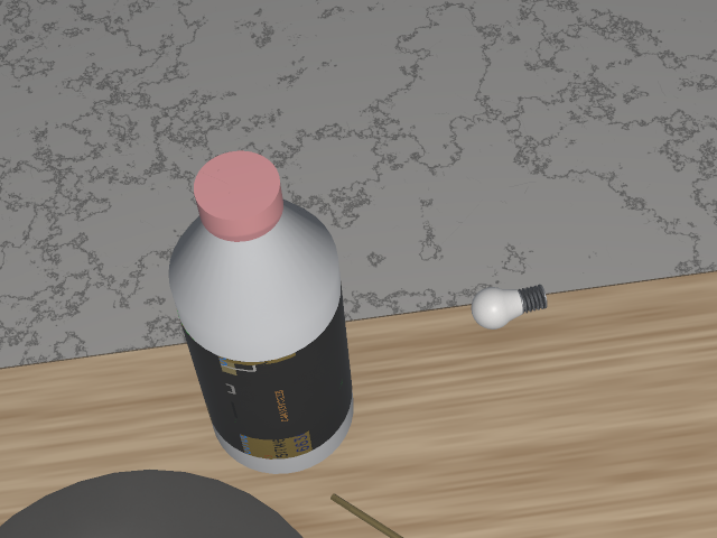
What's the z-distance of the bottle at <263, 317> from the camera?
18.6 in
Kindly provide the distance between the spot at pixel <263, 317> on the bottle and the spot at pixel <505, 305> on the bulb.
6.2 in
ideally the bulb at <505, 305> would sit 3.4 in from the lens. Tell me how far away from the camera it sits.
23.4 in
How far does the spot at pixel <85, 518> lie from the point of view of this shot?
21.7 in
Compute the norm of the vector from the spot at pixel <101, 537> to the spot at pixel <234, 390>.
3.8 in
